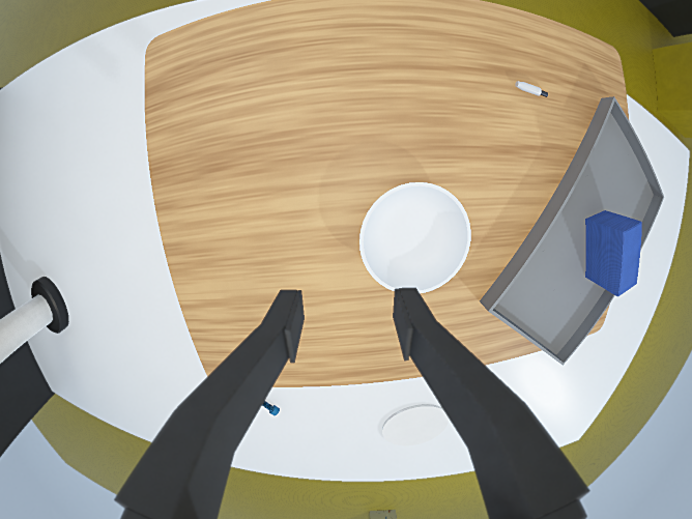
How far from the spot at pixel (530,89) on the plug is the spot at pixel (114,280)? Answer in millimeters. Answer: 483
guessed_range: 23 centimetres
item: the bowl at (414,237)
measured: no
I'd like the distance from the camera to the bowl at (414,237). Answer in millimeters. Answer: 237
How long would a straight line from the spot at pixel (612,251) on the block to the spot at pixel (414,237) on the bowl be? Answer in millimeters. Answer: 217
